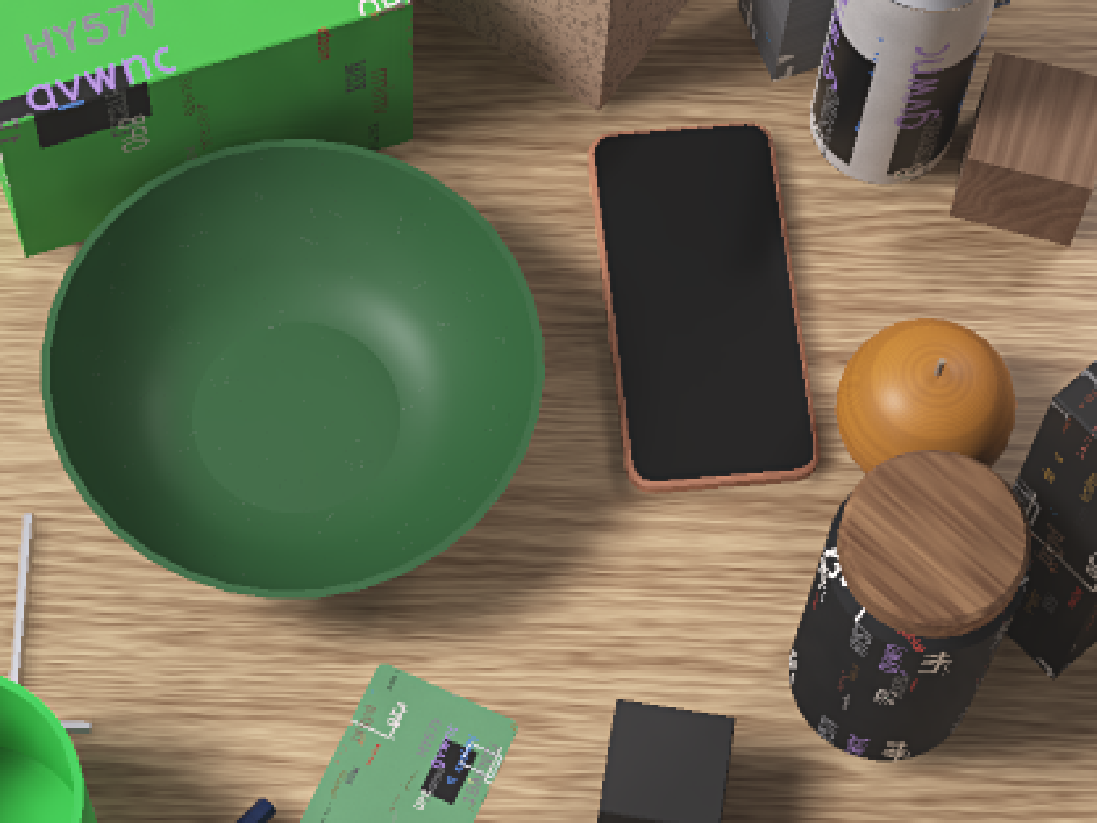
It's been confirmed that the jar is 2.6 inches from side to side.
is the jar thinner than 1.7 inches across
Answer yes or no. No.
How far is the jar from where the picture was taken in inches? 45.2 inches.
